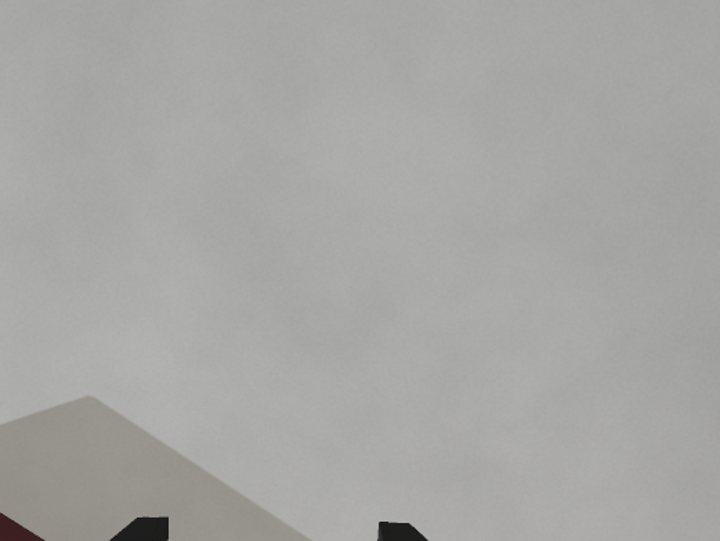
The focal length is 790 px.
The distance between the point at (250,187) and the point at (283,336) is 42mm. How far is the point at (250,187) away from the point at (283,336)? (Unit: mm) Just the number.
42
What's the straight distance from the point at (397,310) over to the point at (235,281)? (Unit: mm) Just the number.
44
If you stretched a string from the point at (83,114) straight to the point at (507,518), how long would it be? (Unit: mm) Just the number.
163
